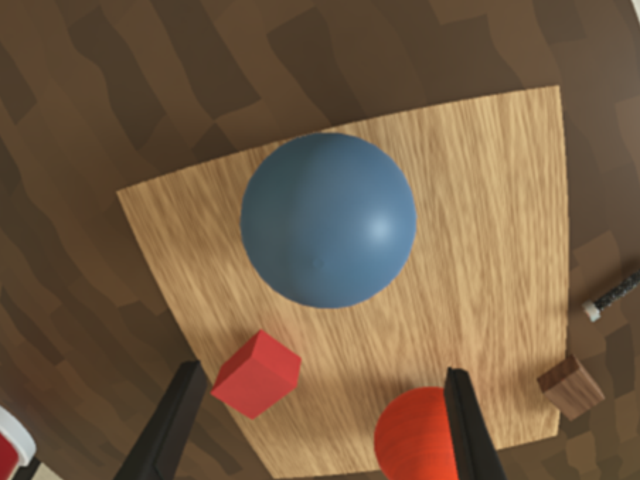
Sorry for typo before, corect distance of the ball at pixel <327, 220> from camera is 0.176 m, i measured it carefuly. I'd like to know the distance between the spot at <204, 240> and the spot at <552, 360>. 0.284 m
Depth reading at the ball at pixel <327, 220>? 0.176 m from the camera.
